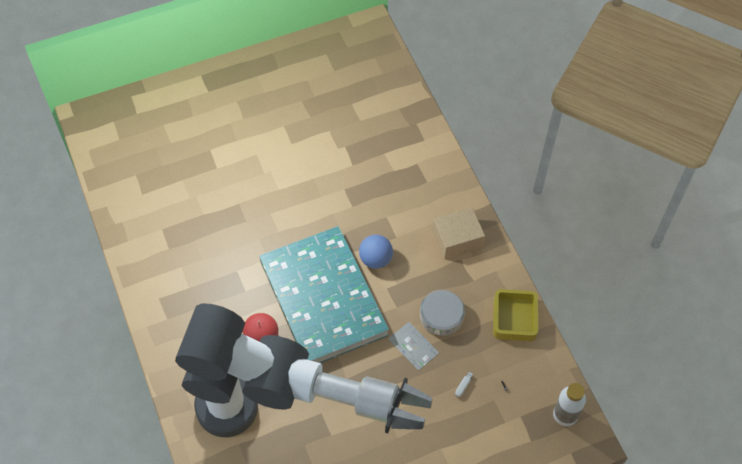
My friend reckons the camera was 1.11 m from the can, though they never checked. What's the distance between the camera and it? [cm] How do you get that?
True span ~ 8.5 cm
Endpoints: (419, 312), (464, 312)
Span in the image = 464 - 419 = 45 px
Focal length ~ 1140 px
Depth = focal length * true span / span in the image = 1140 * 8.5 / 45 = 215.3 cm
